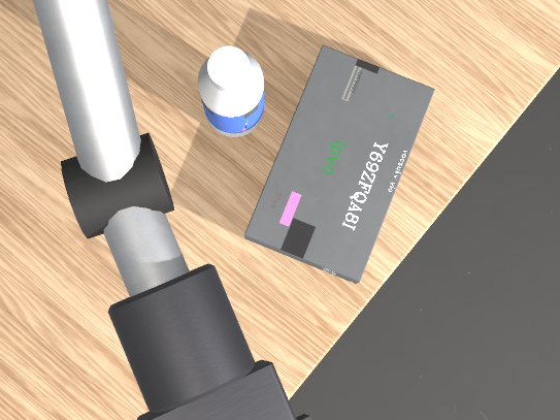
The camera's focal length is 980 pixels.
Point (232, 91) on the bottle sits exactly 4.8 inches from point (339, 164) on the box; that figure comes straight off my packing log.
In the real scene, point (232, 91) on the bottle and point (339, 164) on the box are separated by 4.8 inches, point to point.
